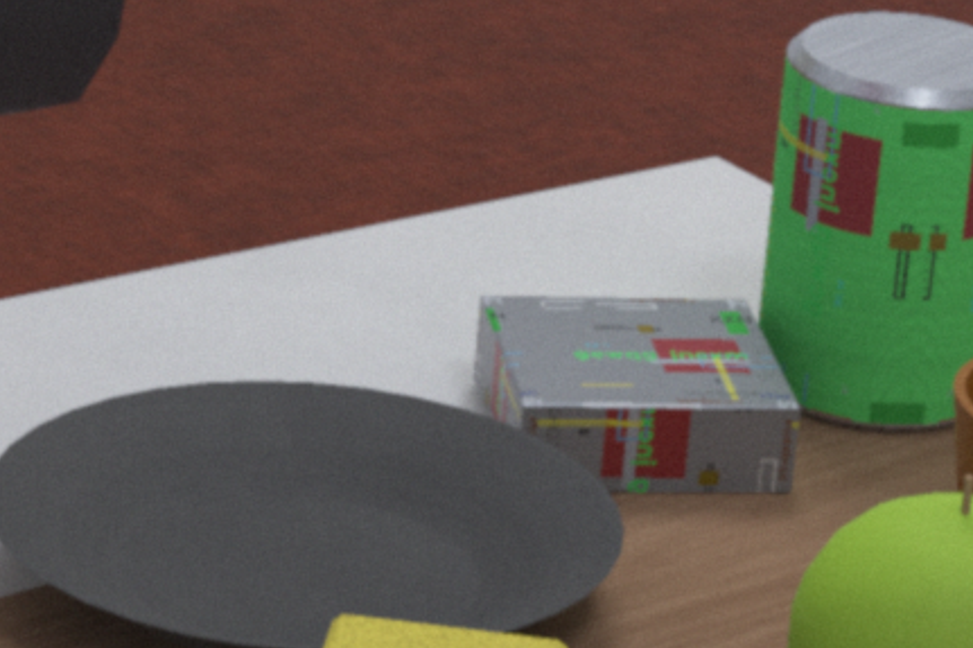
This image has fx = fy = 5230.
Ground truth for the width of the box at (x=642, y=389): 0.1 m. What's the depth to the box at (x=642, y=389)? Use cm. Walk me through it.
Real span = 10.0 cm (your figure)
Edge pixels: (479, 392), (792, 397)
Apparent span = √((792 - 479)² + (397 - 392)²) = 313 px
Depth = focal length · real span / apparent span = 5230 · 10.0 / 313 = 167.1 cm
